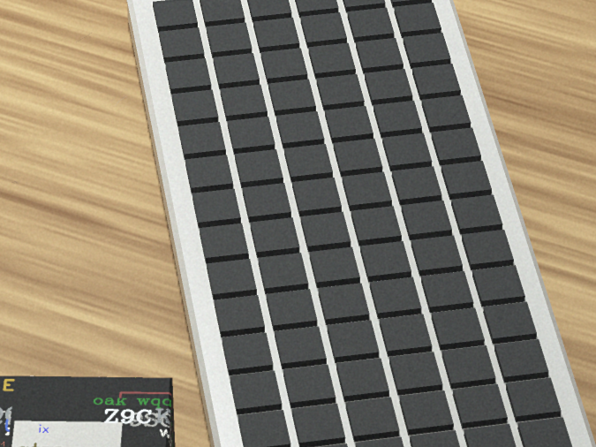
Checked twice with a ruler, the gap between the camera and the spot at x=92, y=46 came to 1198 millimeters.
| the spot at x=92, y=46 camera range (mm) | 1198 |
